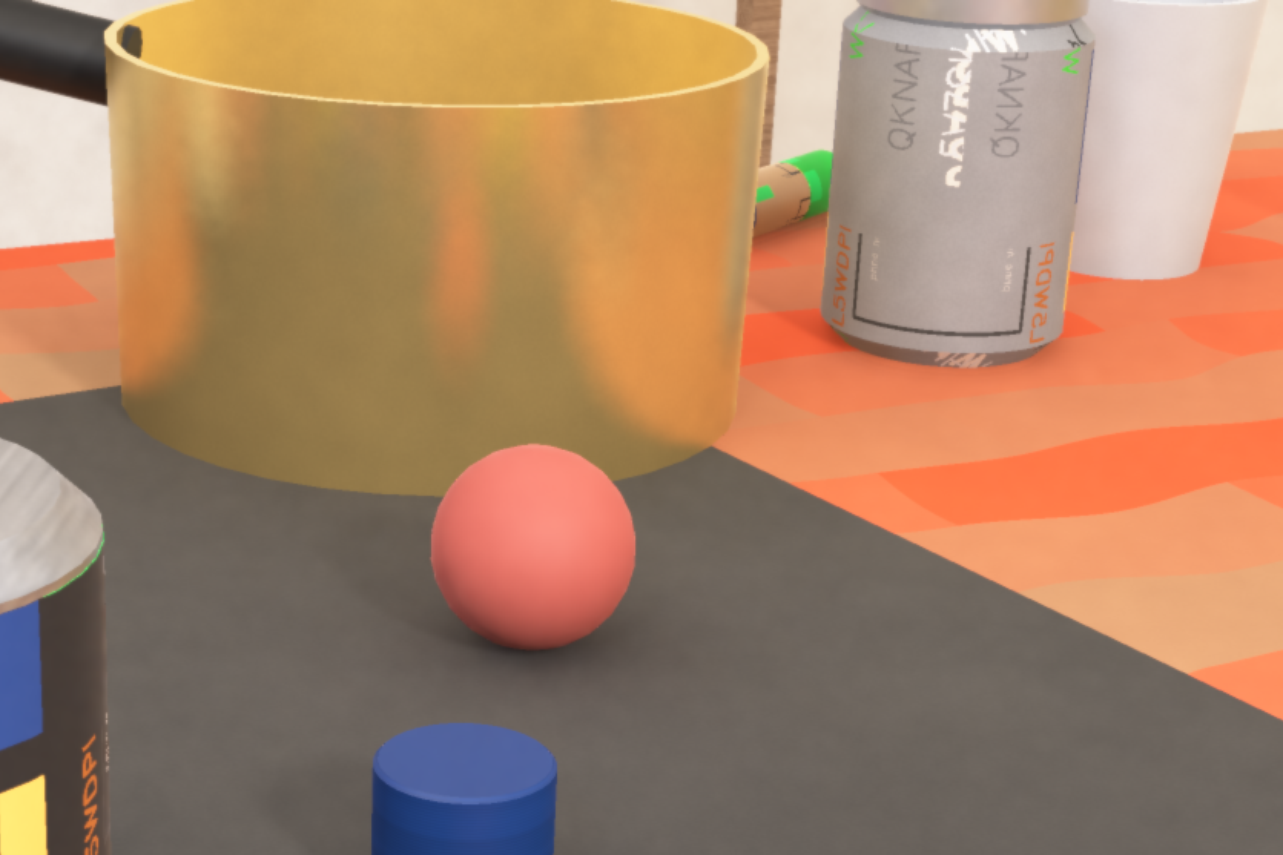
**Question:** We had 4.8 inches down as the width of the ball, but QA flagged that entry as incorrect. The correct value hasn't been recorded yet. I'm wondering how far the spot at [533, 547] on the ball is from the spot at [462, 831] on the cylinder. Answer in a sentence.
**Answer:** I'd say 4.5 inches.

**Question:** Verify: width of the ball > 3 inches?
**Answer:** Nope

